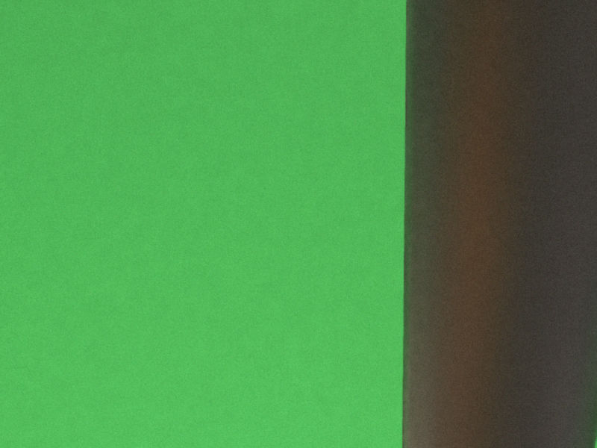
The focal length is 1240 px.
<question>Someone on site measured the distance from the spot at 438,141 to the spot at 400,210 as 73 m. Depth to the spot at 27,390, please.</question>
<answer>72 in</answer>
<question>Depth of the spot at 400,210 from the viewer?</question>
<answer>87.4 in</answer>
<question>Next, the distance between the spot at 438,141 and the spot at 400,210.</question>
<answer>Roughly 72.9 in. The 73 m figure must have the wrong number or unit.</answer>
